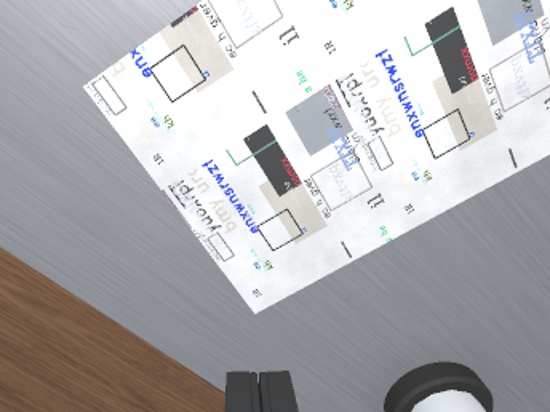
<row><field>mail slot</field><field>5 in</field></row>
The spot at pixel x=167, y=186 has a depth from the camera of 11 in.
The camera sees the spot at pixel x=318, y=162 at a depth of 12 in.
